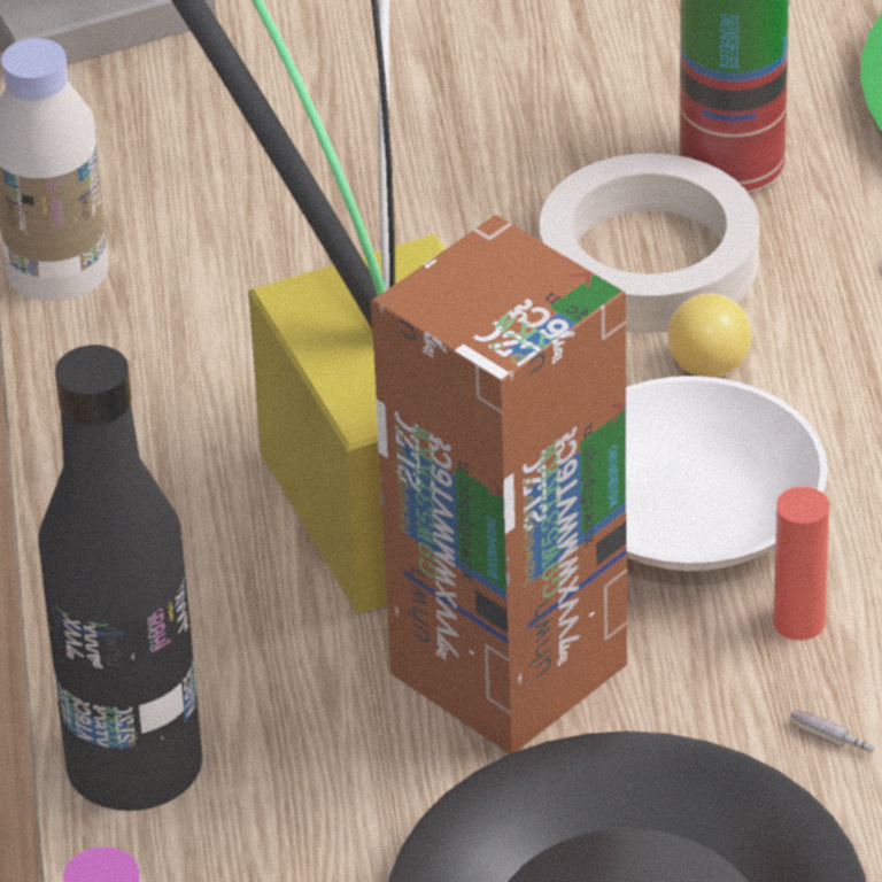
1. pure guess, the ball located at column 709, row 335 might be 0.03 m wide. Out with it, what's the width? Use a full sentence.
In reality, the ball located at column 709, row 335 is 0.04 m wide.
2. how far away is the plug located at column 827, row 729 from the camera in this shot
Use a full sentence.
The plug located at column 827, row 729 sits 2.05 m from the camera.
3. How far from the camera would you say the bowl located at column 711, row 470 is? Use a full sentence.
Seen from the camera, the bowl located at column 711, row 470 lies at a depth of 2.18 m.
